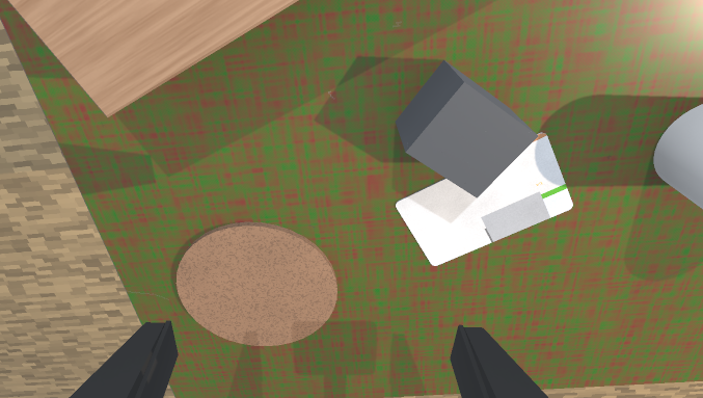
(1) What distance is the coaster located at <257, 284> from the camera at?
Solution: 268 mm
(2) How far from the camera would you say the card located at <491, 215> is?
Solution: 250 mm
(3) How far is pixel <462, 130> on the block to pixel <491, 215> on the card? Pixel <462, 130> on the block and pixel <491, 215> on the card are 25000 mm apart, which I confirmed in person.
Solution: Roughly 84 mm. The 25000 mm figure must have the wrong number or unit.
